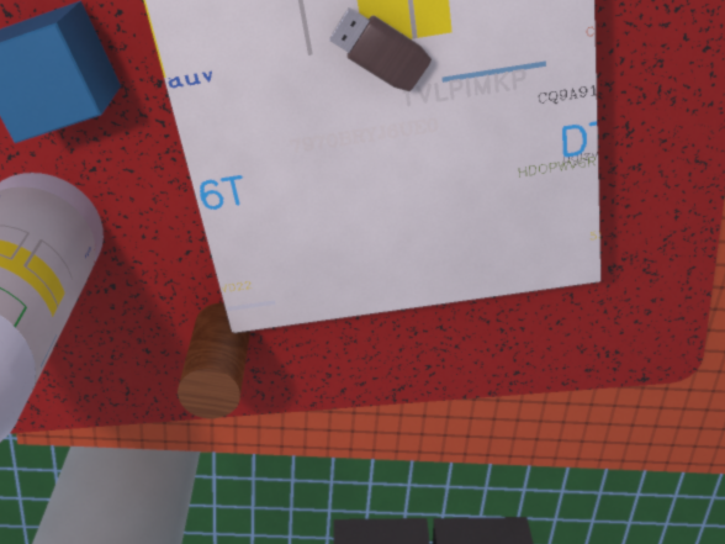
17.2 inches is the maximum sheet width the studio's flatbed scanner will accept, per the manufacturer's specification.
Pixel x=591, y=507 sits 54.9 inches from the camera.
